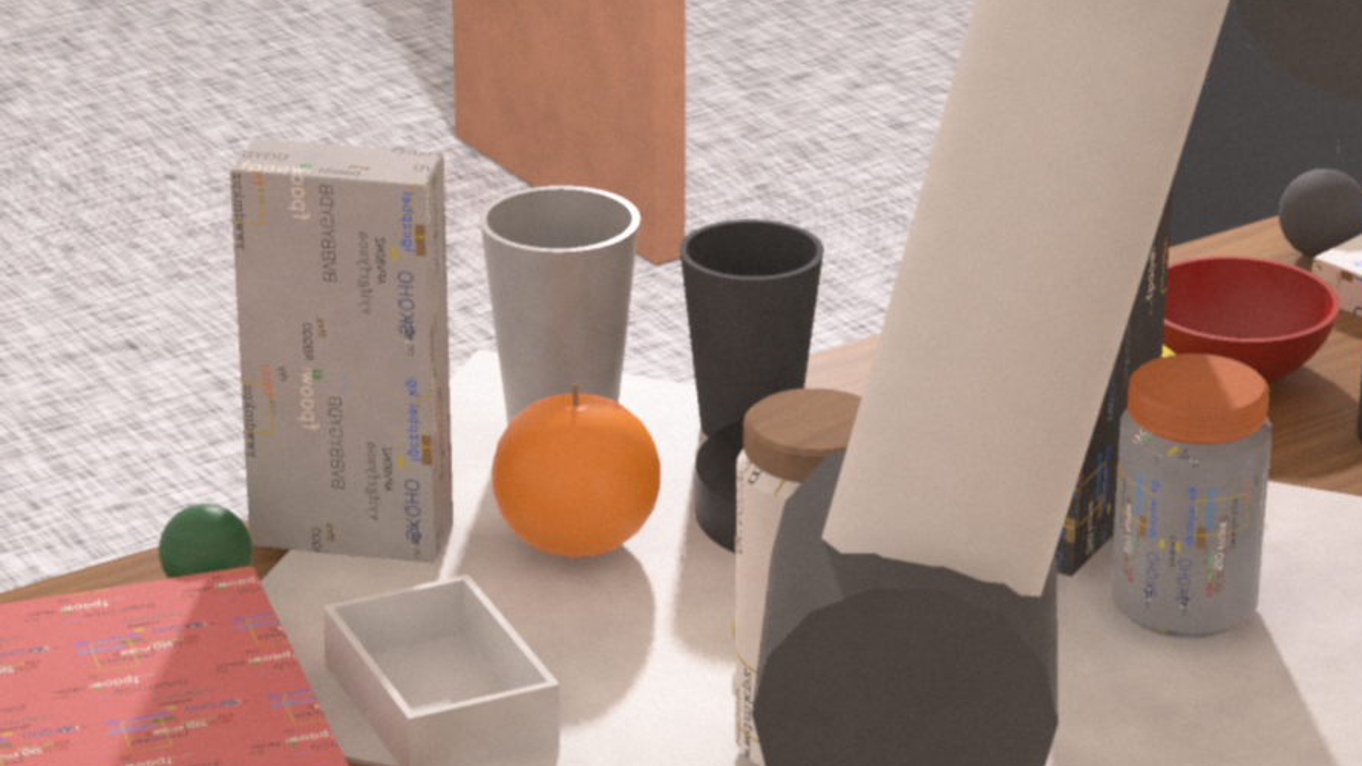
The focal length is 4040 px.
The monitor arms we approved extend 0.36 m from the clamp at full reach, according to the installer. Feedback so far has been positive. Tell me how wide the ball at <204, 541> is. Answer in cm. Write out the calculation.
Depth ≈ 171.0 cm
Edge pixels: (160, 545), (248, 531)
Span in pixels = √((248 - 160)² + (545 - 531)²) = 89 px
Actual span = depth × span in pixels / focal length = 171.0 × 89 / 4040 = 3.8 cm
